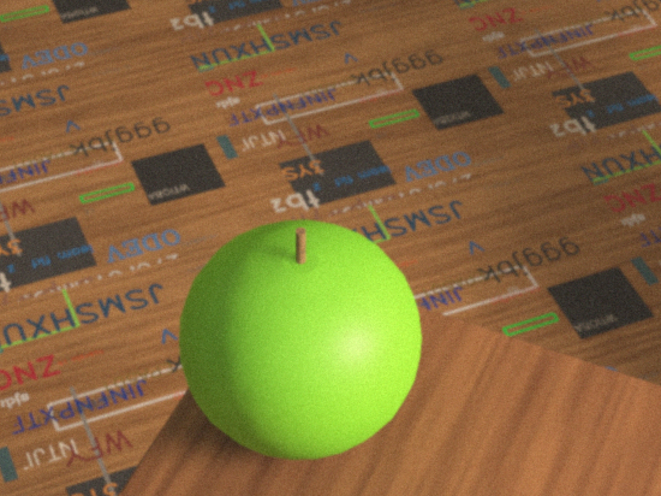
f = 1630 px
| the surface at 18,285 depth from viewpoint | 83.4 centimetres |
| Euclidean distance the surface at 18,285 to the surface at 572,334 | 28.3 centimetres |
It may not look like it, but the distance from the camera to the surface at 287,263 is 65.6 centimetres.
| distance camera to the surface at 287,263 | 65.6 centimetres |
